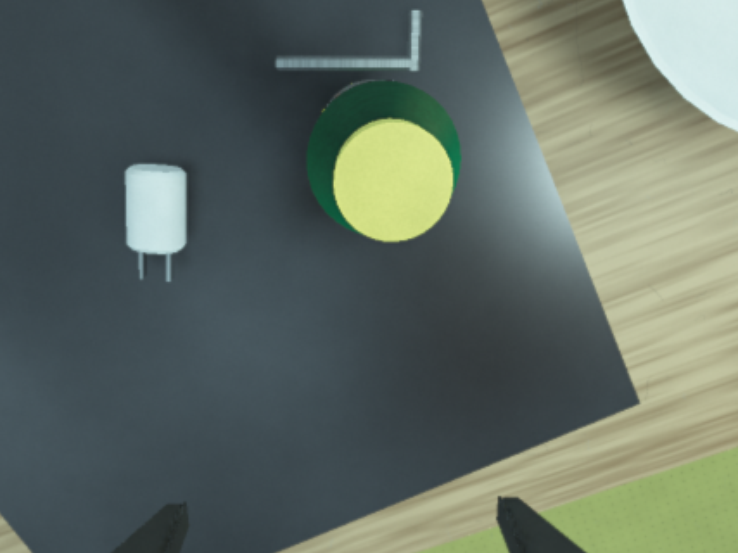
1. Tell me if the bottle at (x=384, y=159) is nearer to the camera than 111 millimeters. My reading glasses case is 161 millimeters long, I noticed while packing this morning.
no
